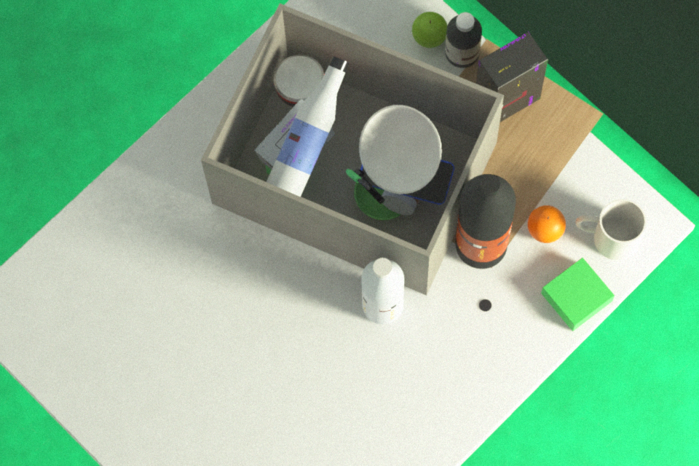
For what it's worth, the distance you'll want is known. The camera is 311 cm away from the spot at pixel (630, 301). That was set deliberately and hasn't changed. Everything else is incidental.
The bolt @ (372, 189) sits 248 cm from the camera.
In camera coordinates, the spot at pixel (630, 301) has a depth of 311 cm.
